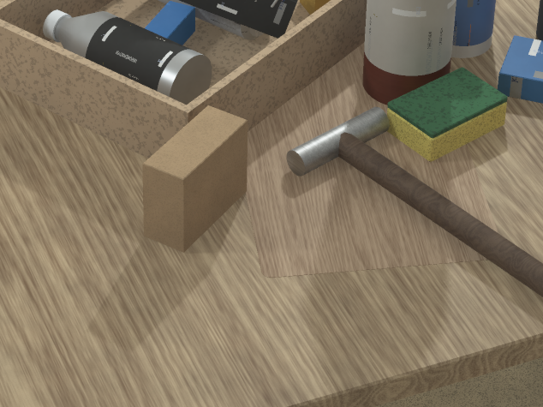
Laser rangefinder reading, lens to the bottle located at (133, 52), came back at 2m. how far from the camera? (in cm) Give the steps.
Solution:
Depth ≈ 200.0 cm (given)
There's nothing to calculate: the depth is 200.0 cm.
